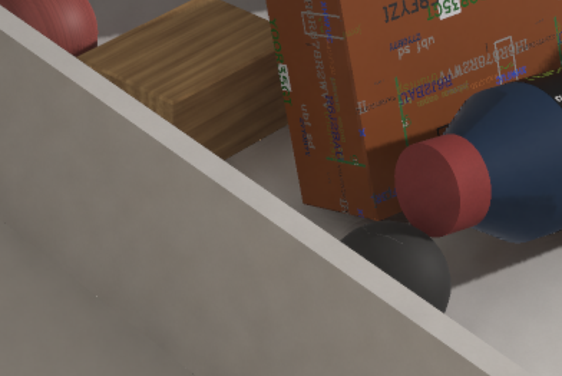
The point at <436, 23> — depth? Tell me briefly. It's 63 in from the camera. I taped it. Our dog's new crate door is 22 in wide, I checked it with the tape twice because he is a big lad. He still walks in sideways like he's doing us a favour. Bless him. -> 63 in, as you mentioned.
